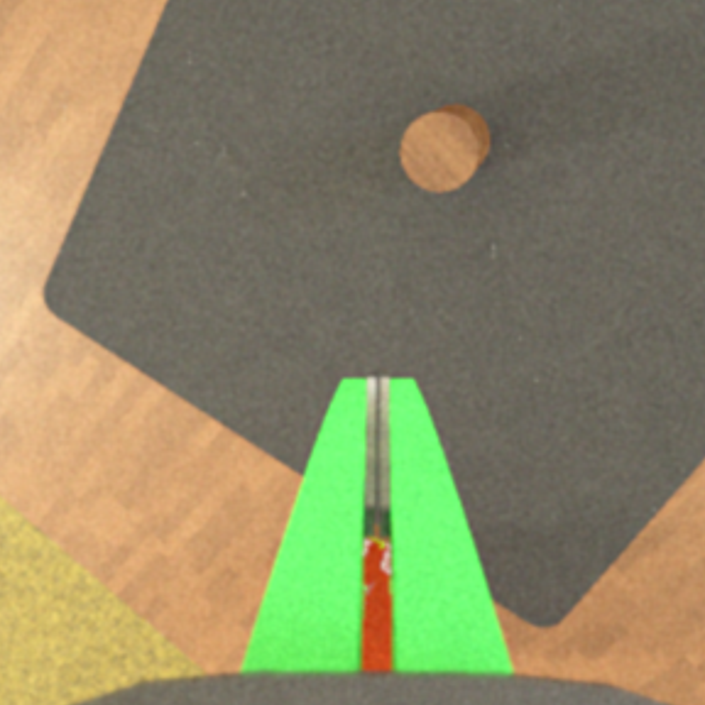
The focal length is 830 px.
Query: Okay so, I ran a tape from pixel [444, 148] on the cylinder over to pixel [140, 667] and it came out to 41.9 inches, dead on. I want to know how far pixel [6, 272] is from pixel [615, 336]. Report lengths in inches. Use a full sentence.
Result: A string stretched from pixel [6, 272] to pixel [615, 336] would measure 9.5 inches.
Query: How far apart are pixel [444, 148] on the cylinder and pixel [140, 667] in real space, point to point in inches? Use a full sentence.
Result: Between pixel [444, 148] on the cylinder and pixel [140, 667], the distance is 41.9 inches.
